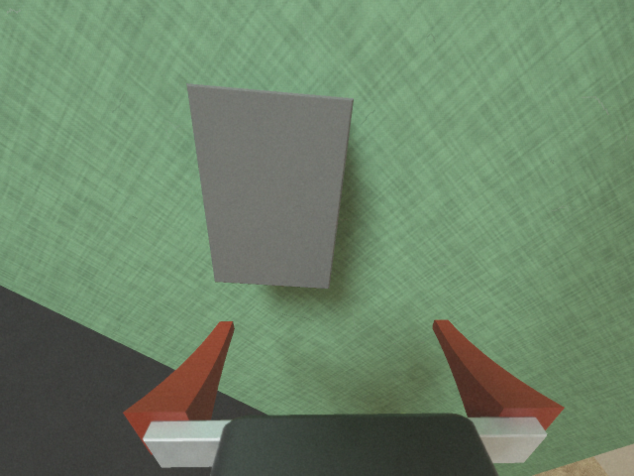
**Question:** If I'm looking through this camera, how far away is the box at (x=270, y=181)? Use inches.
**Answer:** about 4.6 inches

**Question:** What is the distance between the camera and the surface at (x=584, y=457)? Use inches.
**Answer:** about 14.2 inches

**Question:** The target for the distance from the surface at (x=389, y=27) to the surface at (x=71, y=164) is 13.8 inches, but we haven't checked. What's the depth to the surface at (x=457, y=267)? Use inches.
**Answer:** about 8 inches

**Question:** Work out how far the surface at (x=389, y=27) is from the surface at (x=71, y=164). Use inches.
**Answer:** about 8.1 inches

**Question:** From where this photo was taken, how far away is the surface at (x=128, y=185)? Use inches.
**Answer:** about 6.7 inches

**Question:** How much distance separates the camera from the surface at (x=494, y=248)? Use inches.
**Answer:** about 7.6 inches

